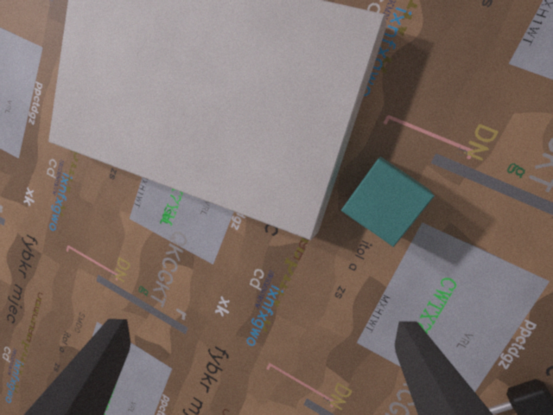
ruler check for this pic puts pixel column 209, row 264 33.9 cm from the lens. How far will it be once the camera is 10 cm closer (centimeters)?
That would be 23.9 cm.
